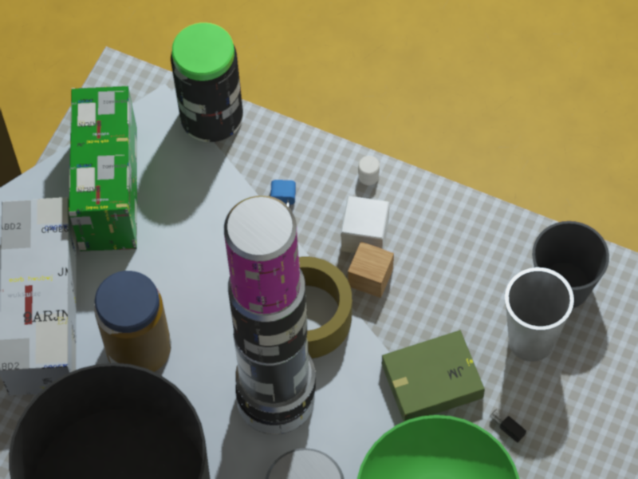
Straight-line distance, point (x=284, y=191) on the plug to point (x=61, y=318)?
Looks like 1 ft.

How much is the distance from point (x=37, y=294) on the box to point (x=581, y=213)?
I get 3.7 ft.

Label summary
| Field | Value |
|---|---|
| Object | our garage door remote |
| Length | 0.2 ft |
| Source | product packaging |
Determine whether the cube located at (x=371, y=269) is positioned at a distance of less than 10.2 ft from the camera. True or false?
true

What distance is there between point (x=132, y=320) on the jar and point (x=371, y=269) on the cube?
I'd say 0.9 ft.

